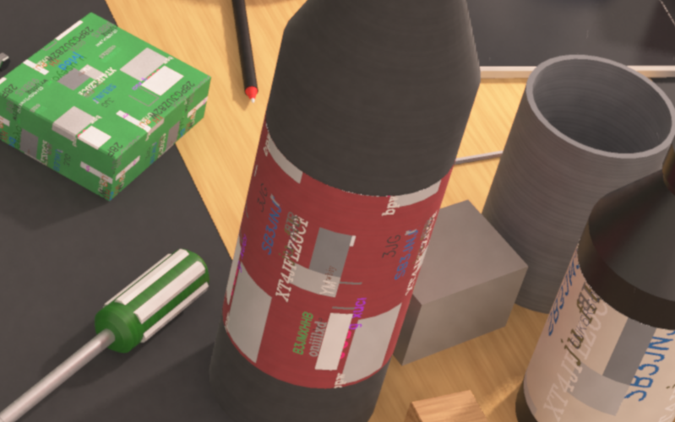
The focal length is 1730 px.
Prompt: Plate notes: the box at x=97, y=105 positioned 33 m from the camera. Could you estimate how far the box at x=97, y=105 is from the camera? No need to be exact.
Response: Roughly 33 inches. The 33 m figure must have the wrong number or unit.

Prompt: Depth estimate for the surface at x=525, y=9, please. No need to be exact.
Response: 39 inches.

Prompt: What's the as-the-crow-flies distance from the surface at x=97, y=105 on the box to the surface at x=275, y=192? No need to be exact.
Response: 8 inches.

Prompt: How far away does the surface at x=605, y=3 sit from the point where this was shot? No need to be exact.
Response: 40 inches.

